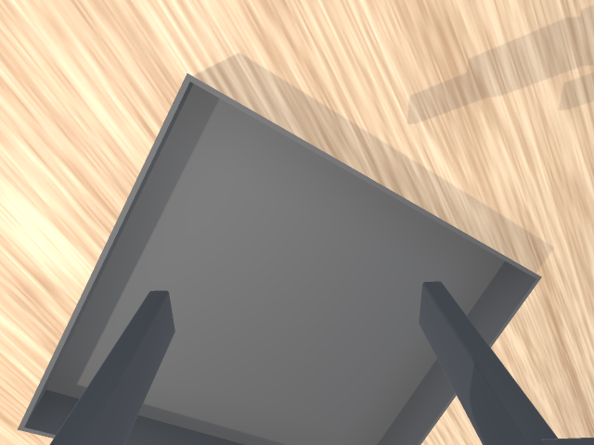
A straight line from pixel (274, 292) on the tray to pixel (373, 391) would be 5 in long.
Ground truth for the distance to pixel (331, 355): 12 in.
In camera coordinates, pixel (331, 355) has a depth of 12 in.
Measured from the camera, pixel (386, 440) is 13.2 in away.
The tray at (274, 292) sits 11 in from the camera.
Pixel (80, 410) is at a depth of 2.7 in.
